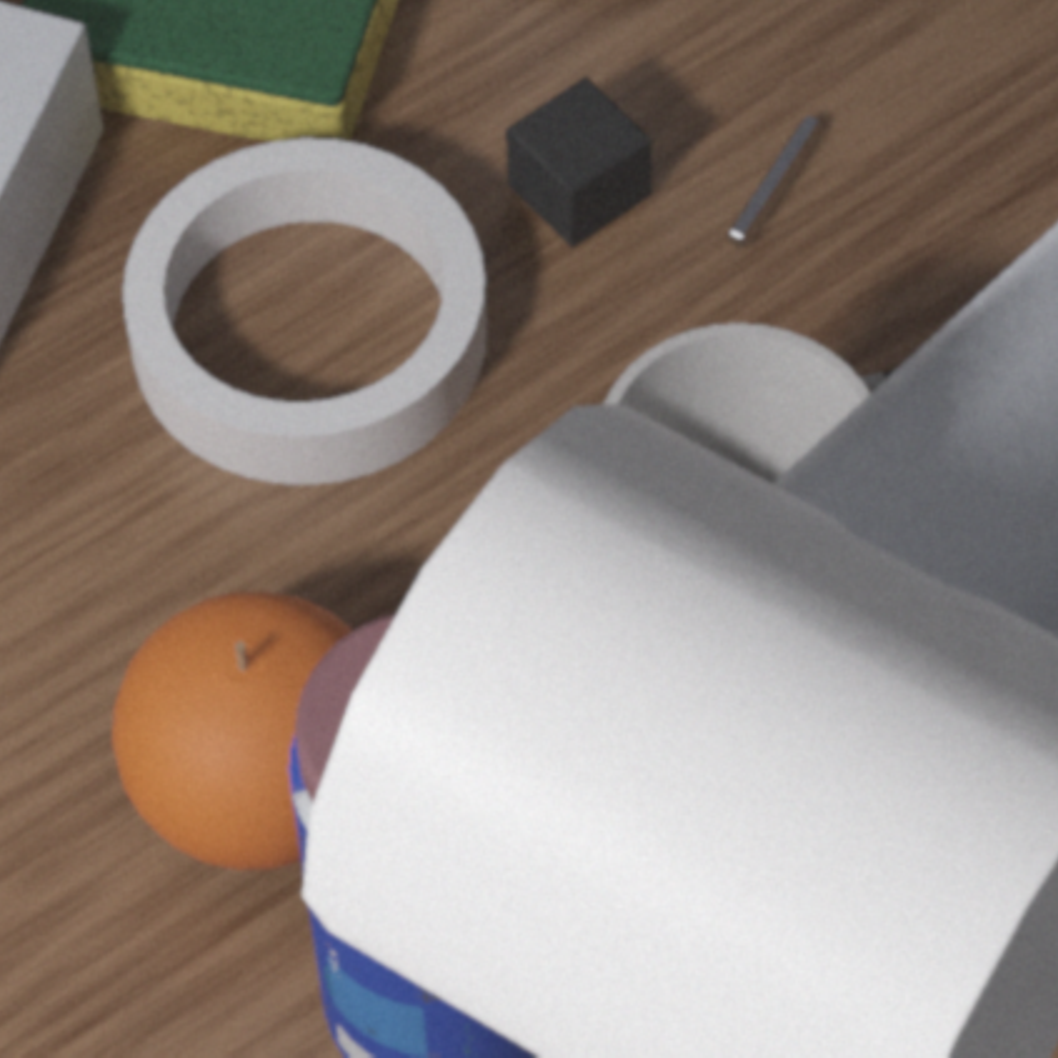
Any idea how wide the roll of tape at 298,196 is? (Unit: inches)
4

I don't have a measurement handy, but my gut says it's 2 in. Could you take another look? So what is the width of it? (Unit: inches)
4

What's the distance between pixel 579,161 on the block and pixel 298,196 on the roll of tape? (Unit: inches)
3

